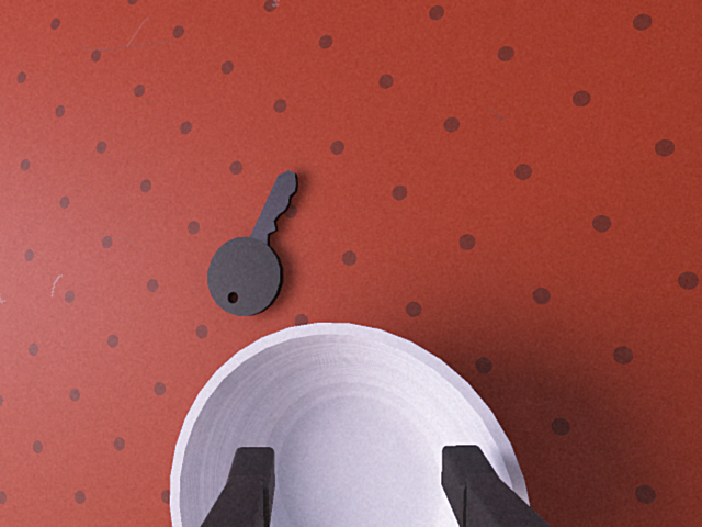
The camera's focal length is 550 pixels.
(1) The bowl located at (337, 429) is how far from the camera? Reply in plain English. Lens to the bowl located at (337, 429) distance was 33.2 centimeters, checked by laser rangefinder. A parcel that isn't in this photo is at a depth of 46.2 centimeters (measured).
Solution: The answer is 33.2 centimeters.
